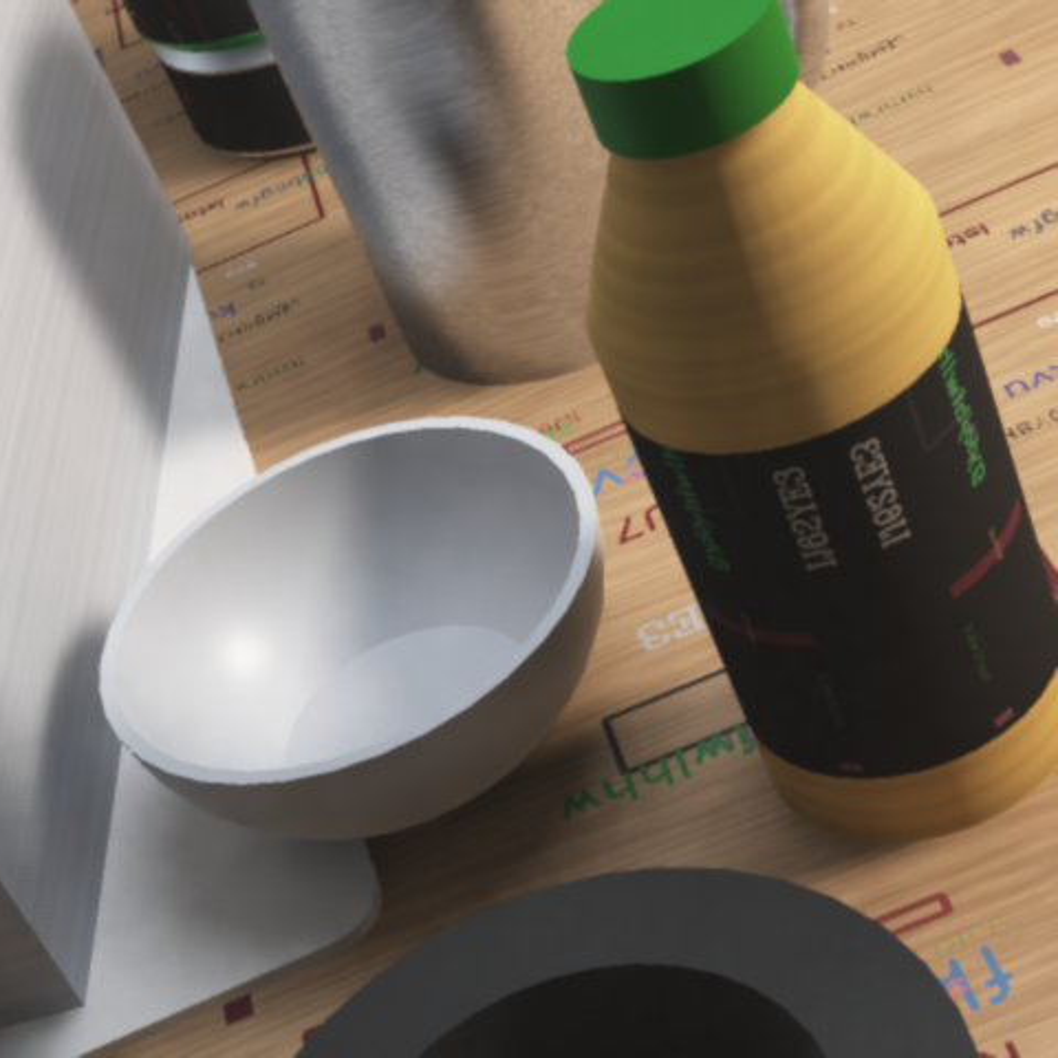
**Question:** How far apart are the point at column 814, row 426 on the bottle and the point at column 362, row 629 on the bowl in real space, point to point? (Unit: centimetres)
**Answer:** 15.1 centimetres.

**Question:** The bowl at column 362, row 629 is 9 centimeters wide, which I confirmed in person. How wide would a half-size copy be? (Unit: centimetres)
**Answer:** 4.5 centimetres.

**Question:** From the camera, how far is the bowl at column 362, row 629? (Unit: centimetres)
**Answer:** 49.5 centimetres.

